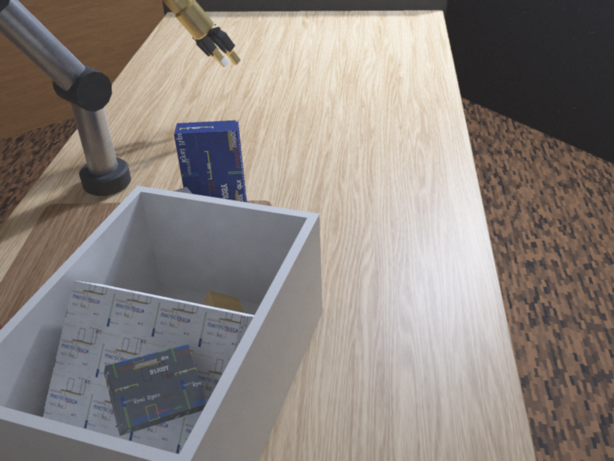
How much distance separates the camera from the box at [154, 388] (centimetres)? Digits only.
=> 65.6
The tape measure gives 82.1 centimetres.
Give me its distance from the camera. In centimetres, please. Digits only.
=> 82.1
